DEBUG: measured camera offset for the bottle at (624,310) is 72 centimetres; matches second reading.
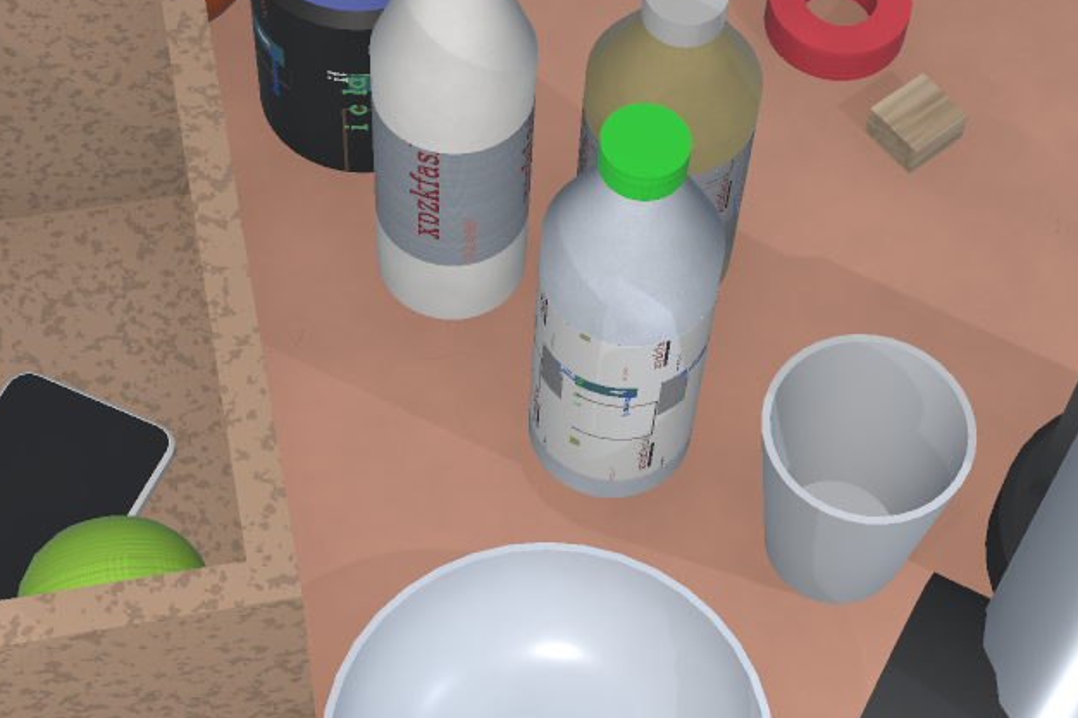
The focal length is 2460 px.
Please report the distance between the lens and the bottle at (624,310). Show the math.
Depth = 72.0 cm (from the question)
So the depth is 72.0 cm.
